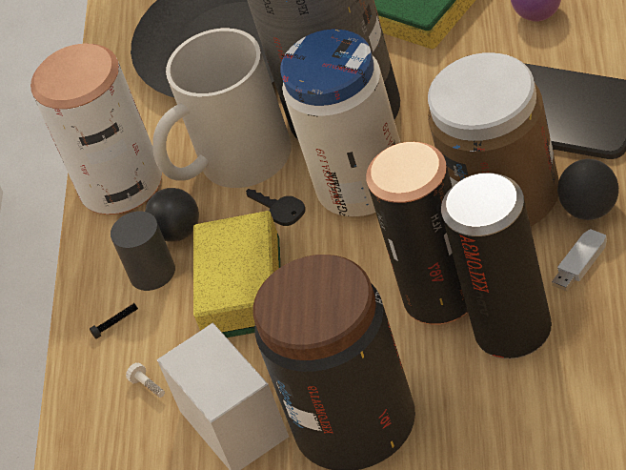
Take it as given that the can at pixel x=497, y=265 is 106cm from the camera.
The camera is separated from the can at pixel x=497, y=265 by 106cm.
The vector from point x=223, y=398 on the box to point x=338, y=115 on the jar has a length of 17cm.
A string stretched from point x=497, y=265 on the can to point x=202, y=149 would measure 25cm.
